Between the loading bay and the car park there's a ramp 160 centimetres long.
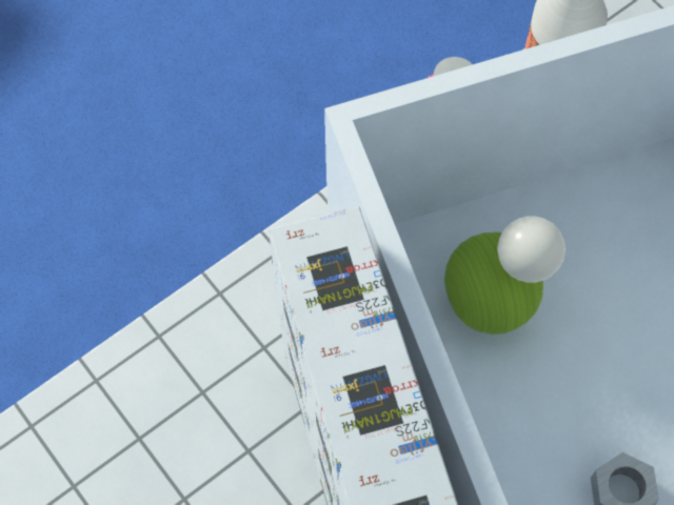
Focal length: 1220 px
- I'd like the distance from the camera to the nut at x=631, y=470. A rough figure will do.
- Maybe 81 centimetres.
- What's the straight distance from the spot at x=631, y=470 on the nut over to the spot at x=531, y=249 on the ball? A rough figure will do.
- The distance is about 17 centimetres.
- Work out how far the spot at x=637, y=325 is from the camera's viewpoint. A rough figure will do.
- 87 centimetres or so.
